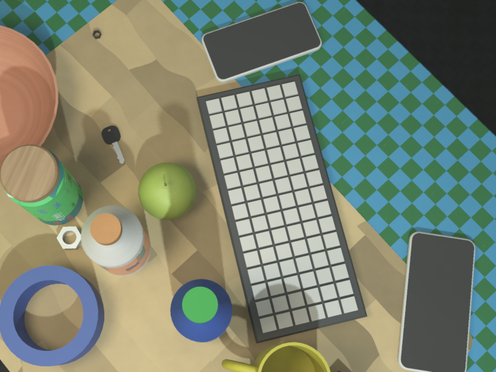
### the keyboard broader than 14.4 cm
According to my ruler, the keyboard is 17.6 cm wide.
yep

